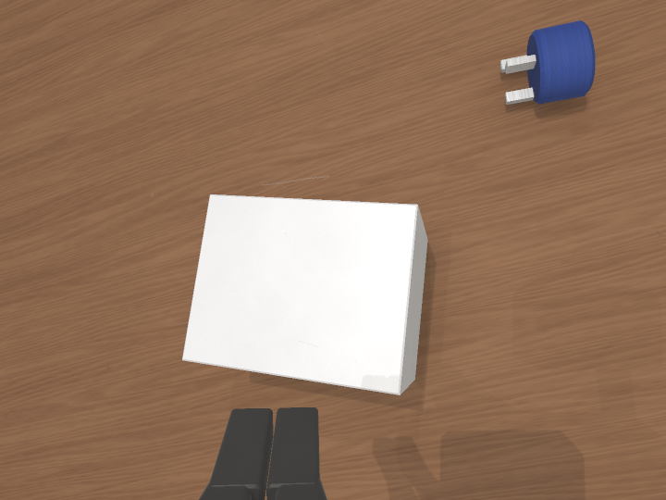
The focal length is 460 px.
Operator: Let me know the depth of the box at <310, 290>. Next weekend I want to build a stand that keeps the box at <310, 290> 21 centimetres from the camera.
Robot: The depth is 21.8 centimetres.
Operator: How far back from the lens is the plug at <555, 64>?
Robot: Around 25.3 centimetres.
